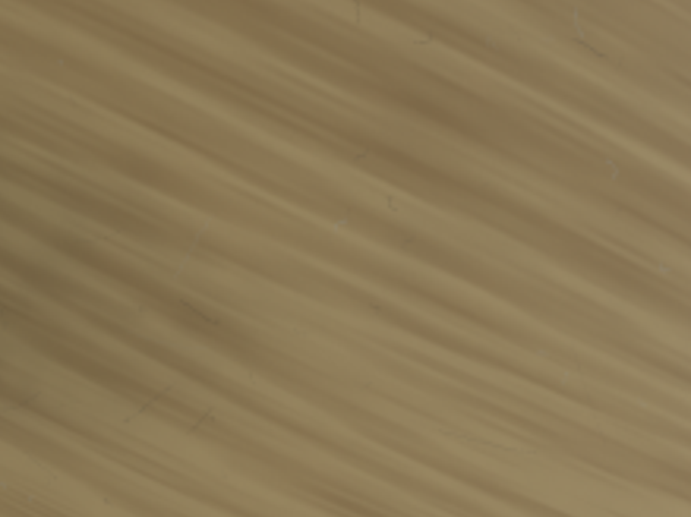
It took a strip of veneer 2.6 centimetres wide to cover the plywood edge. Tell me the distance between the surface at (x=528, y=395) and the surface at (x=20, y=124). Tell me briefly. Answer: roughly 12.4 centimetres
